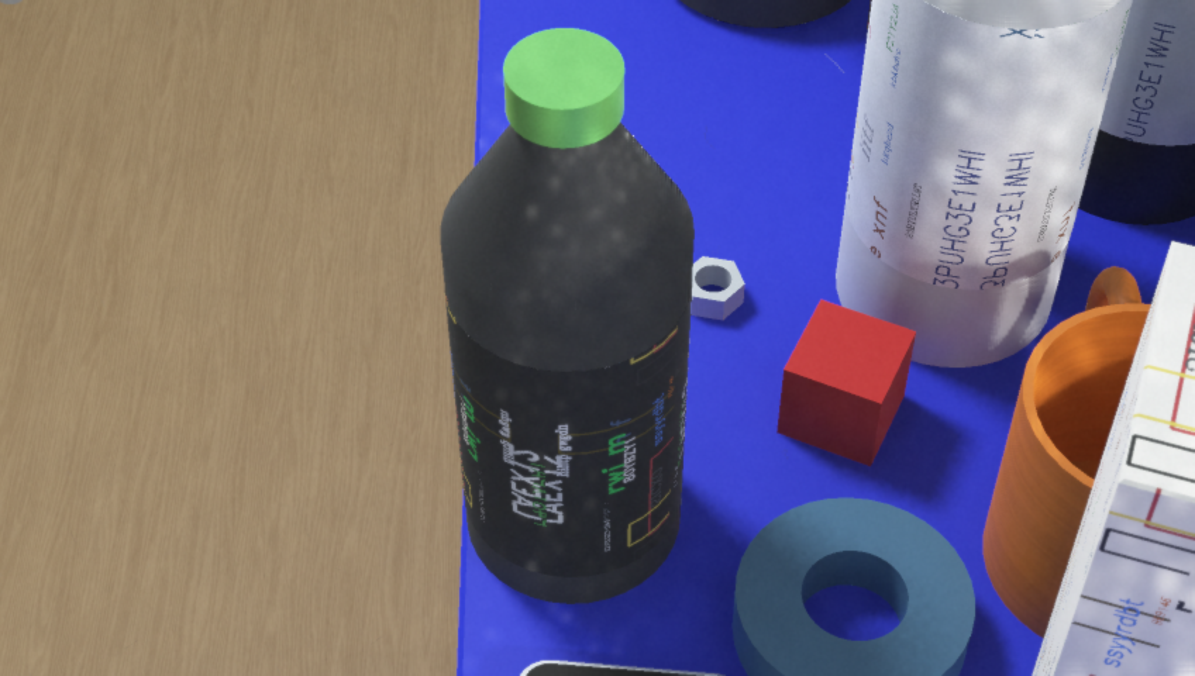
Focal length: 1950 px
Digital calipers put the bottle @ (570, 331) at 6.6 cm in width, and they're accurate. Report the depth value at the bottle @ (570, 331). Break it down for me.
True size = 6.6 cm (given)
Opposite edges: (447, 316), (689, 316)
Size in pixels = 689 - 447 = 242 px
Depth = focal length * true size / size in pixels = 1950 * 6.6 / 242 = 53.2 cm
